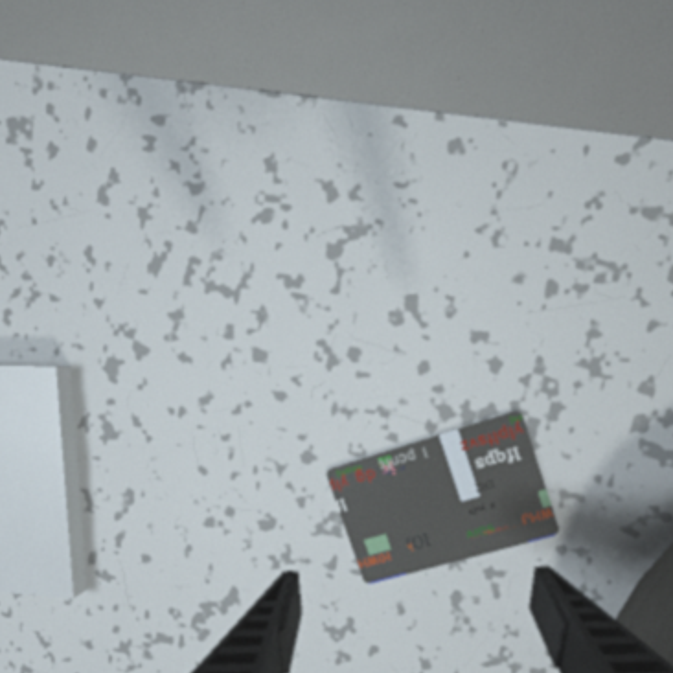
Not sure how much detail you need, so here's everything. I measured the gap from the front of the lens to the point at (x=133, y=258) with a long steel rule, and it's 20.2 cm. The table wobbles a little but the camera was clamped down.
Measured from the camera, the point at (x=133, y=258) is 20.2 cm away.
